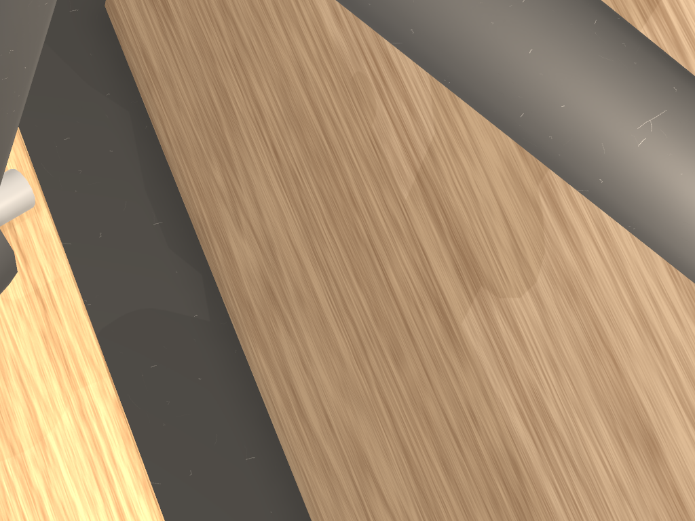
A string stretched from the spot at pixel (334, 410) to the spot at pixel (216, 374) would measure 20.7 centimeters.
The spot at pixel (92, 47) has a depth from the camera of 220.8 centimeters.
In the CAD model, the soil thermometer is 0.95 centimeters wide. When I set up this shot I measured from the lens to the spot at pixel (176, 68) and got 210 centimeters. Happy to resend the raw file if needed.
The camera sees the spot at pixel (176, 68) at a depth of 210 centimeters.
